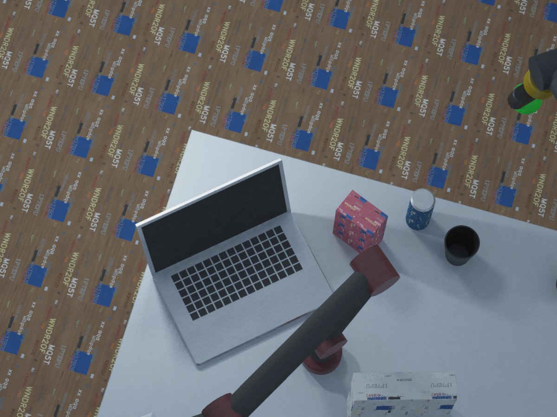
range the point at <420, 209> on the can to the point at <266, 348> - 0.44m
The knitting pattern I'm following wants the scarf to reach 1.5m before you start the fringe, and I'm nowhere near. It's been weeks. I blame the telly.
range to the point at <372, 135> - 4.52m
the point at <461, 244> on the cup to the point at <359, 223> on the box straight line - 0.28m
